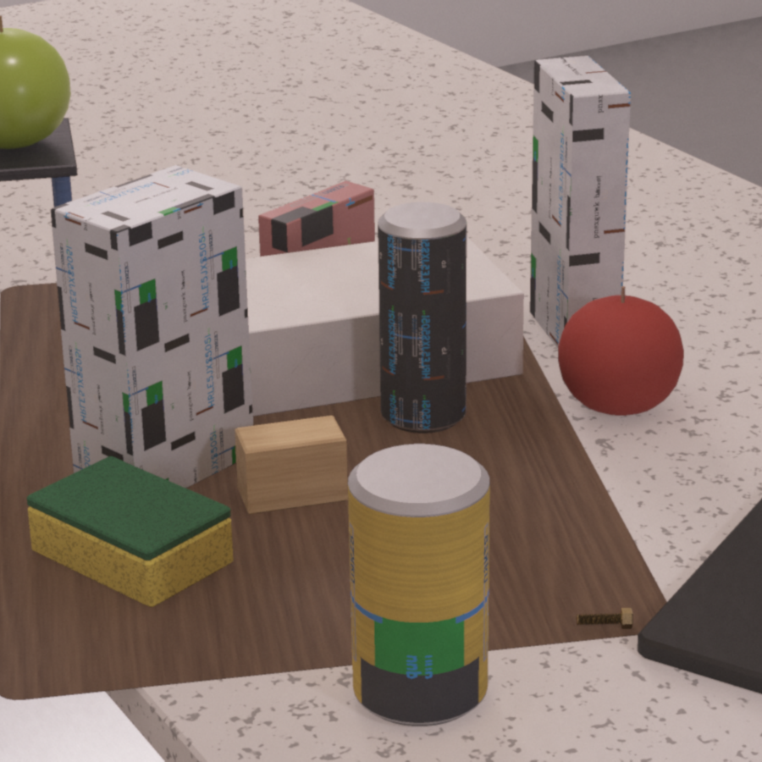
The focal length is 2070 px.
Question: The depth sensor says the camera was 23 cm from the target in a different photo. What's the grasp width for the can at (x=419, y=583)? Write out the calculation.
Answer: Distance from the camera ≈ 97.0 cm
Opposite edges: (350, 585), (488, 585)
Apparent span = 488 − 350 = 138 px
Real span = distance from the camera × apparent span / focal length = 97.0 × 138 / 2070 = 6.5 cm
